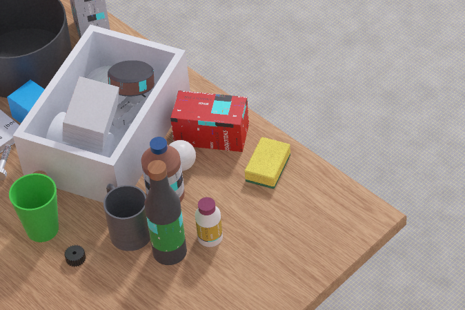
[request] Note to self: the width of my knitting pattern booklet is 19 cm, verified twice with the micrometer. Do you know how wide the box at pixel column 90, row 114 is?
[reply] 8 cm.
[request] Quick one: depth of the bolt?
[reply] 252 cm.
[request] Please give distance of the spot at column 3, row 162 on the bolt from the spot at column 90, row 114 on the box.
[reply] 23 cm.
